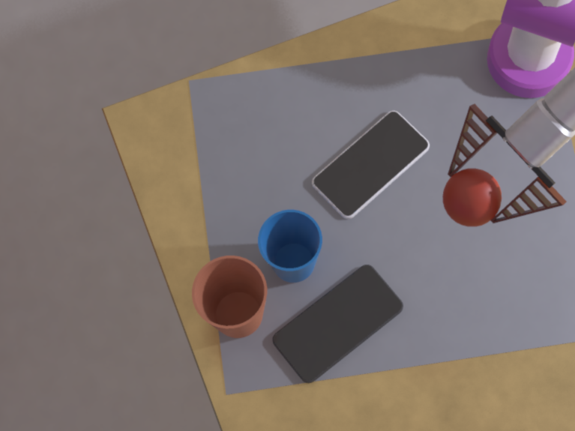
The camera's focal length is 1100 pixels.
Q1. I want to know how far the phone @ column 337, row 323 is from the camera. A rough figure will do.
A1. 1.3 metres

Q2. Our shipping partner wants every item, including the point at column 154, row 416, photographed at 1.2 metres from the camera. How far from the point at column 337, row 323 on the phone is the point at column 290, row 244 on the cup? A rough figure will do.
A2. 0.1 metres

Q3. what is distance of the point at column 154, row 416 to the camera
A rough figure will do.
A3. 2.1 metres

